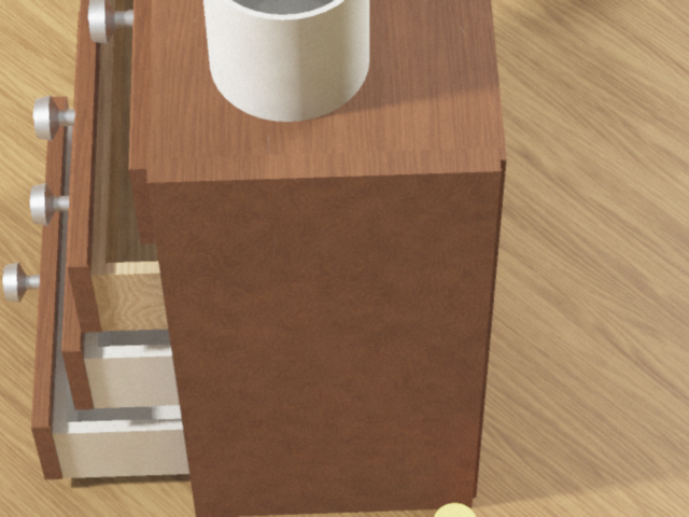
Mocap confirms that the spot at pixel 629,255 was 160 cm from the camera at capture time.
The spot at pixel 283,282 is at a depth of 123.6 cm.
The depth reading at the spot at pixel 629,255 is 160 cm.
